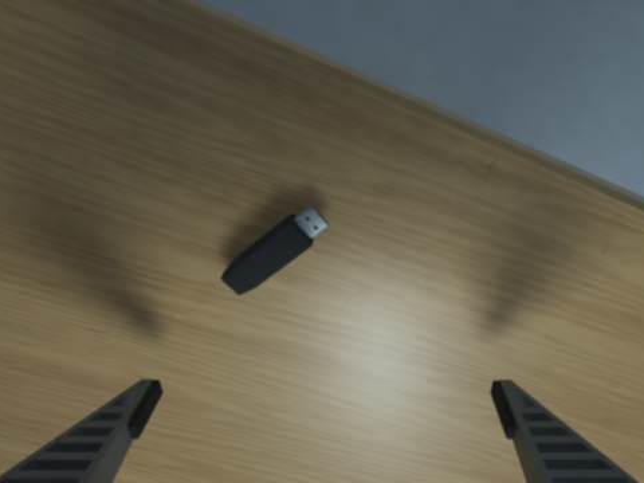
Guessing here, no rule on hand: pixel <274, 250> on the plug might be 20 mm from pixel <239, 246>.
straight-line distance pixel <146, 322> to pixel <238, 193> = 60 mm
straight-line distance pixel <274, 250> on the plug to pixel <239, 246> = 15 mm
